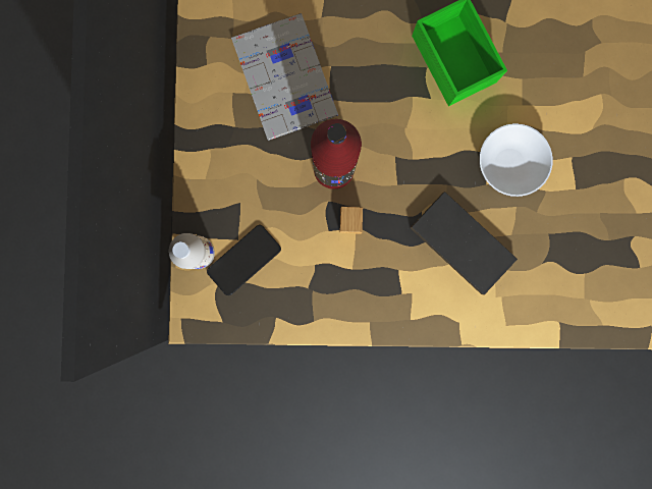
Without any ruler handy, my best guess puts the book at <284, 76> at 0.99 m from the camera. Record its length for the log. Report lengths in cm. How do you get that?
Distance from the camera ≈ 117.5 cm
Opposite edges: (266, 26), (303, 127)
Size in the image = √((303 − 266)² + (127 − 26)²) = 108 px
Focal length ≈ 550 px
Actual size = distance from the camera × size in the image ÷ focal length = 117.5 × 108 ÷ 550 = 23.1 cm
